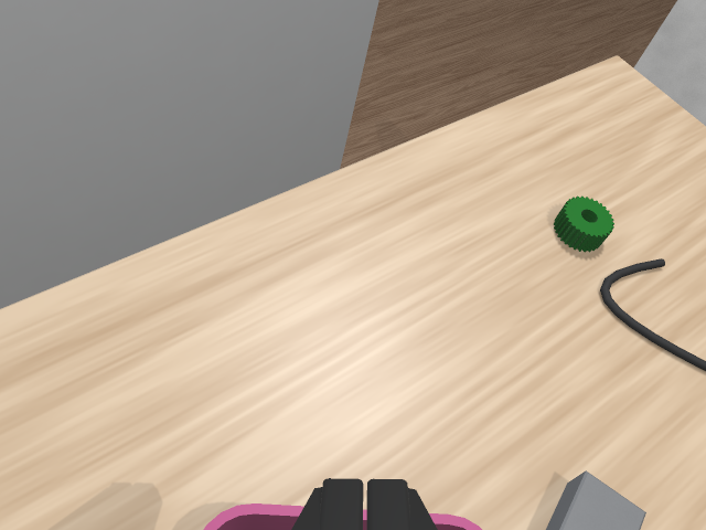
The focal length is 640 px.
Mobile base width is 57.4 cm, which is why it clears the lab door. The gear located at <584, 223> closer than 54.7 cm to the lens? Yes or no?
Yes
